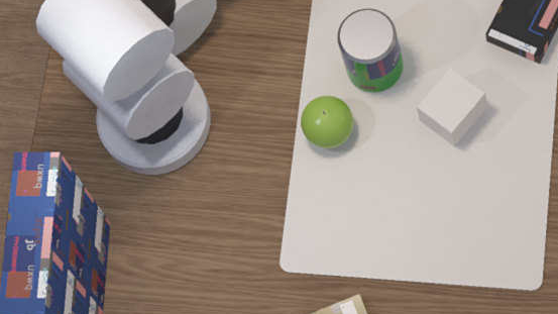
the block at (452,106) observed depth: 2.63 m
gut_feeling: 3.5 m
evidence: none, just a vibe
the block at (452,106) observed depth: 2.63 m
